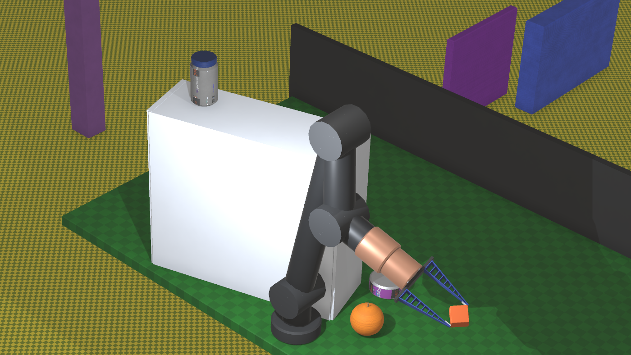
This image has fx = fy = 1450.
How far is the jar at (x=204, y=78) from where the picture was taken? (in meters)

3.15 m

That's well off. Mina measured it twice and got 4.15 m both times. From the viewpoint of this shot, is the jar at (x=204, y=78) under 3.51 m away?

no

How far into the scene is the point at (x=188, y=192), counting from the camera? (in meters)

4.26 m

